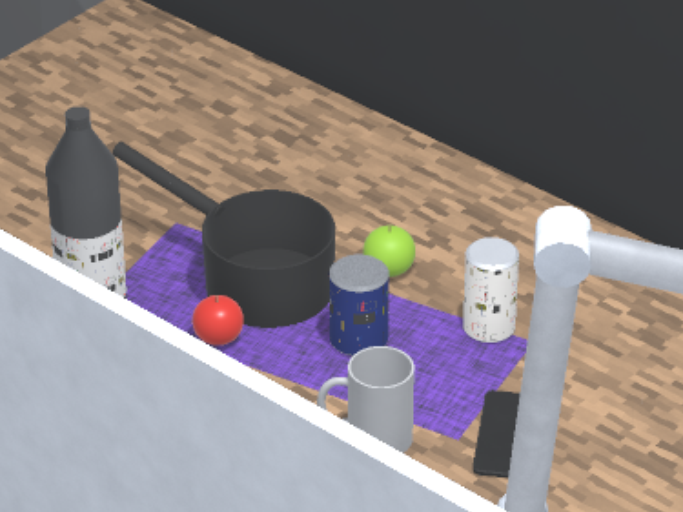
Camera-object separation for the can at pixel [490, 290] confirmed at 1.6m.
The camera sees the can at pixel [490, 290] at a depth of 1.6m.
